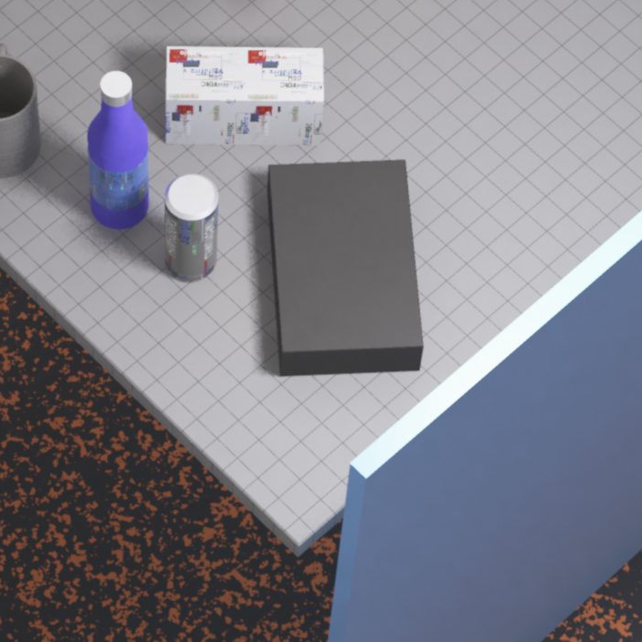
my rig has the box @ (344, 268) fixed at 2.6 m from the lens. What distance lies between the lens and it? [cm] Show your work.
Distance = 260.0 cm (given)
So the depth is 260.0 cm.
